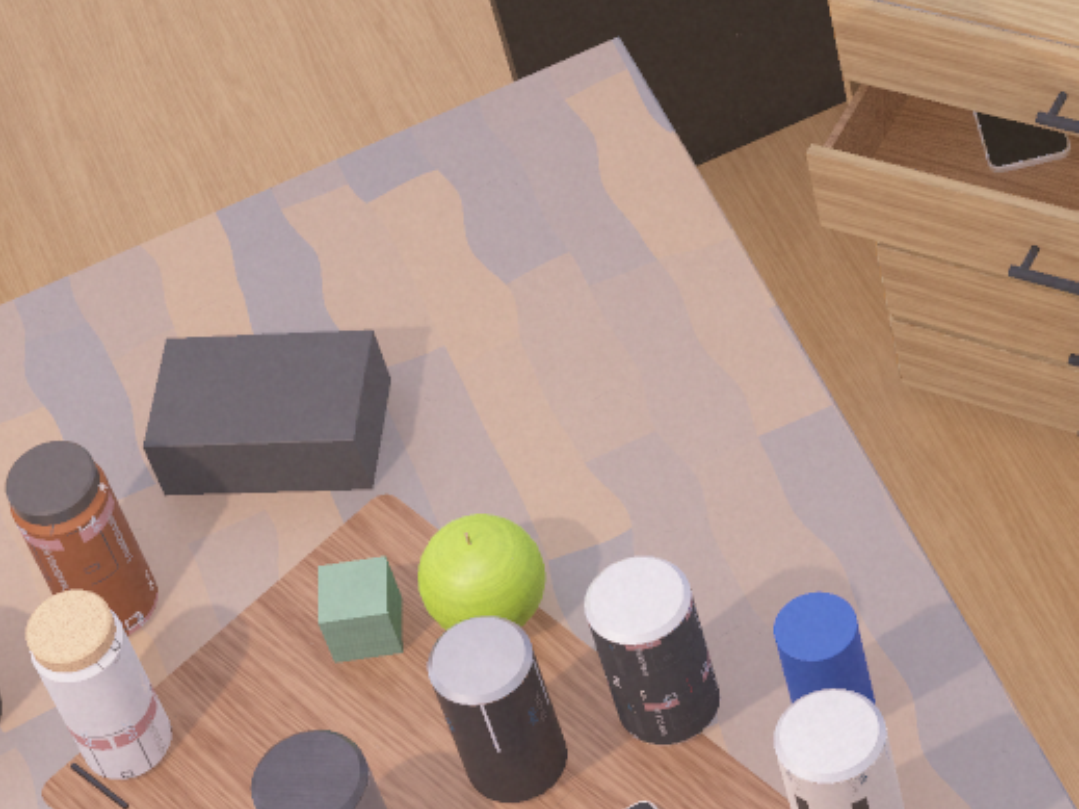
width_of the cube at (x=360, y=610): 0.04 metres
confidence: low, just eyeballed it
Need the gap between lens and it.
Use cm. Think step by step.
True span ≈ 5.3 cm
Endpoints: (319, 615), (400, 603)
Apparent span = √((400 - 319)² + (615 - 603)²) = 82 px
Focal length ≈ 3730 px
Distance from the camera = focal length × true span / apparent span = 3730 × 5.3 / 82 = 241.1 cm
